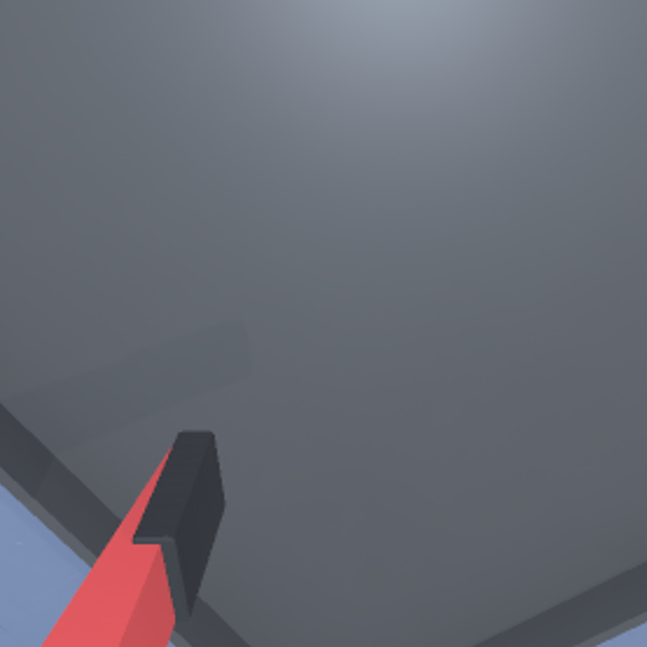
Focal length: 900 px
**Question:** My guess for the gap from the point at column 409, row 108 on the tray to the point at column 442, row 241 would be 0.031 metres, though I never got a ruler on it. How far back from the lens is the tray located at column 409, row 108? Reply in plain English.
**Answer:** Along the camera's viewing axis, the tray located at column 409, row 108 is 0.231 metres out.

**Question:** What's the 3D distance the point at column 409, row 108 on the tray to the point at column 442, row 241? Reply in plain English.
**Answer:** Measured point to point, the point at column 409, row 108 on the tray and the point at column 442, row 241 are 0.039 metres apart.

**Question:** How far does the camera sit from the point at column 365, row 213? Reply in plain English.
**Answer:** The point at column 365, row 213 has a depth from the camera of 0.247 metres.

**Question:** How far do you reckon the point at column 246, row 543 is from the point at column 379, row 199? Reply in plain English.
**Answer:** Going straight from the point at column 246, row 543 to the point at column 379, row 199 covers 0.128 metres.

